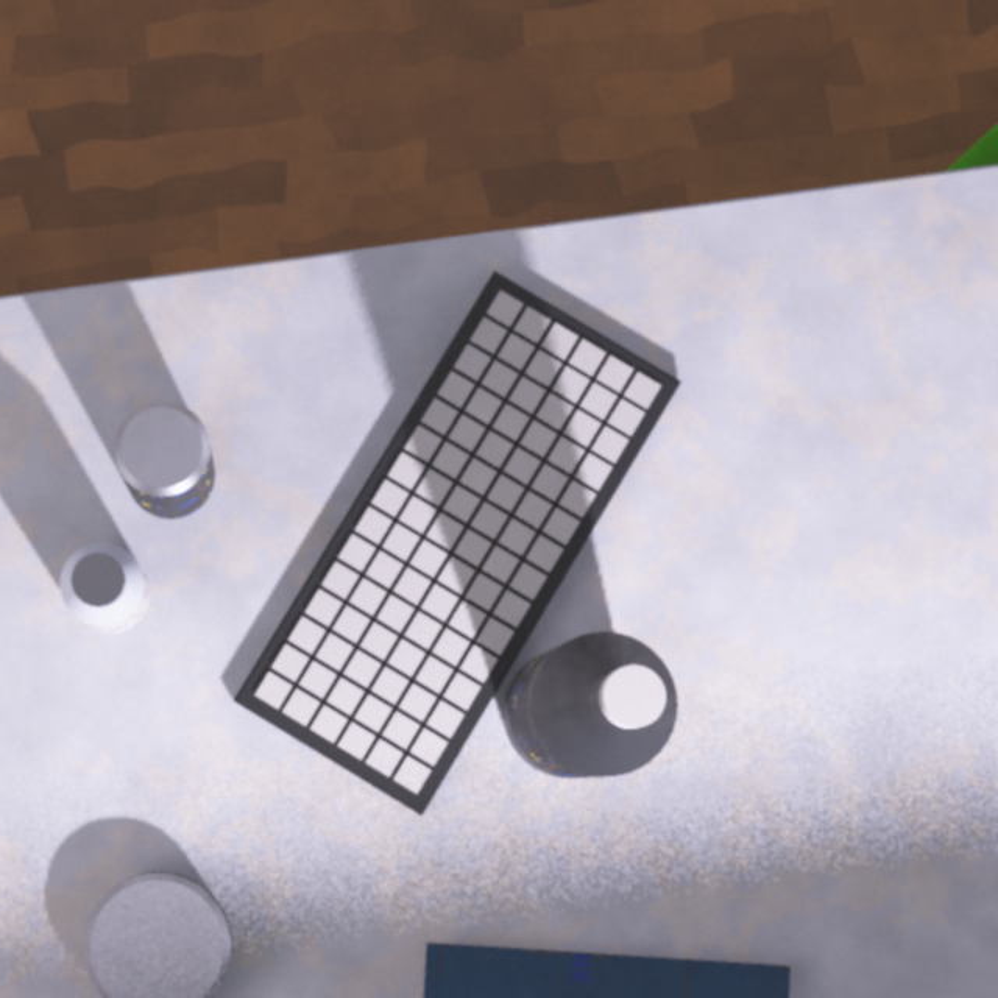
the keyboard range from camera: 159 cm
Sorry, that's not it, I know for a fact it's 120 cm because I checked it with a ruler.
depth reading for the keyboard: 120 cm
